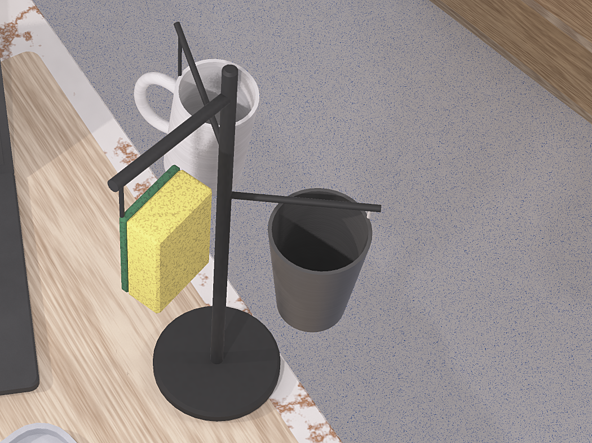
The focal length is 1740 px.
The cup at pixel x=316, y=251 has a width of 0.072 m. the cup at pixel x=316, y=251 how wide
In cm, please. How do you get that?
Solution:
Physical span: about 7.2 cm, as given
Answer: 7.2 cm
